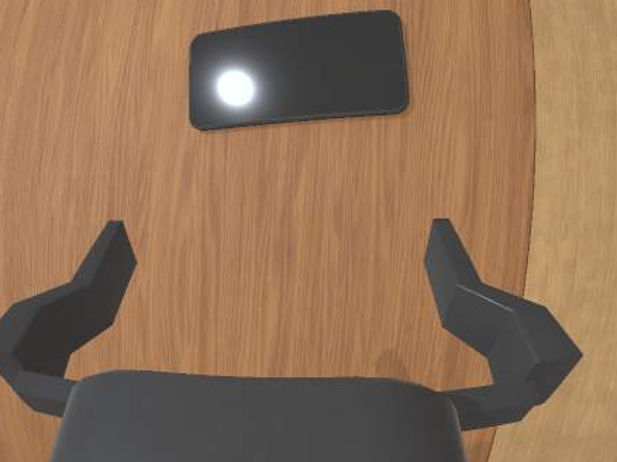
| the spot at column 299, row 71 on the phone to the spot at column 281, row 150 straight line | 5.4 cm |
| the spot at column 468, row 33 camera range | 24.3 cm |
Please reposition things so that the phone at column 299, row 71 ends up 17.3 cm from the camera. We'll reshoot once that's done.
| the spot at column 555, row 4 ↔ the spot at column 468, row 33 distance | 106.5 cm |
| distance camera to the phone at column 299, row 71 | 25.7 cm |
